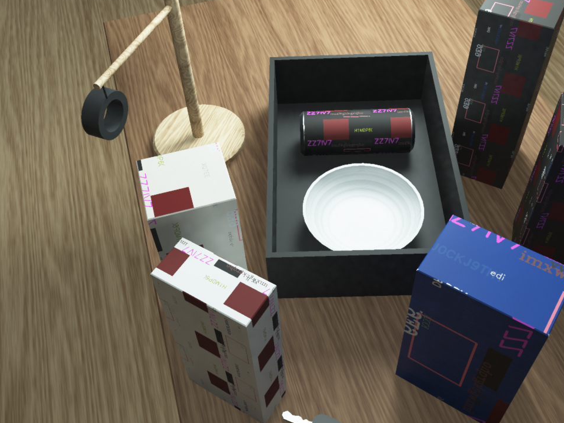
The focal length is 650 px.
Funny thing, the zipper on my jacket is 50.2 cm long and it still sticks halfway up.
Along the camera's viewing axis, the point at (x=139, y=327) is 143.1 cm out.
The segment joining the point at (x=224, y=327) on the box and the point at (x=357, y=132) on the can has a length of 35.6 cm.
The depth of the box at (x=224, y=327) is 47.7 cm.
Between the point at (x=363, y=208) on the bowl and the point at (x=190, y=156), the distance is 26.5 cm.
